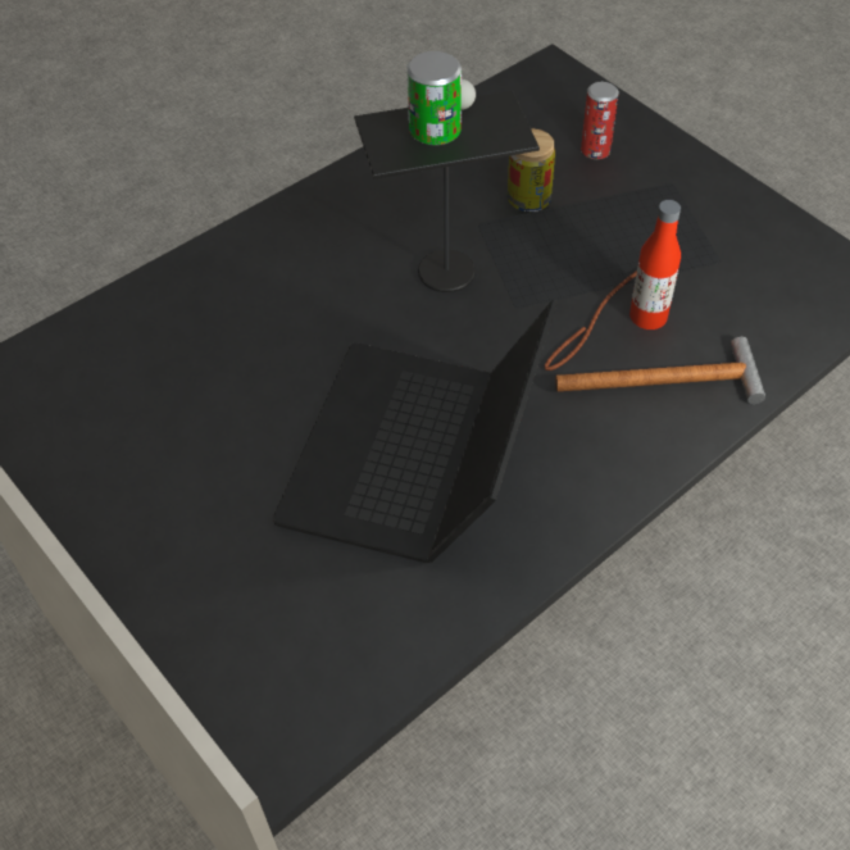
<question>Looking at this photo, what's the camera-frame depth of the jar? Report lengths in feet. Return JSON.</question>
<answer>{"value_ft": 6.2}</answer>
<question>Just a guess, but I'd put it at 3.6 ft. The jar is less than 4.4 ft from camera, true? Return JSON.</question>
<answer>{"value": false}</answer>
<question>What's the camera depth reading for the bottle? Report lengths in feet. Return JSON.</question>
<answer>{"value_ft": 5.6}</answer>
